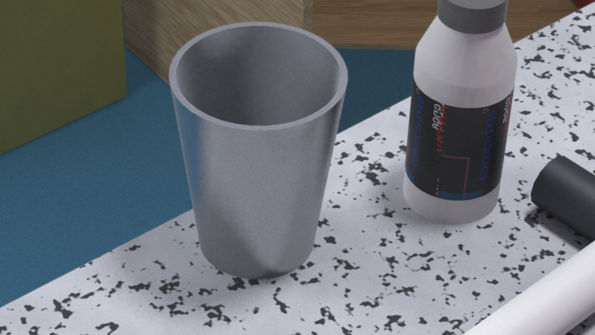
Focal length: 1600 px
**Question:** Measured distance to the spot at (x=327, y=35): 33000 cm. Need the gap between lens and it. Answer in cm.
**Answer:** I think there's been a mix-up: it looks like 235.8 cm, not 33000 cm.

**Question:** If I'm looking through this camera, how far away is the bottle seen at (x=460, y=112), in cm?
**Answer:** About 70.2 cm.

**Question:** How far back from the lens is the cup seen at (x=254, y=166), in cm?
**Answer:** About 66 cm.

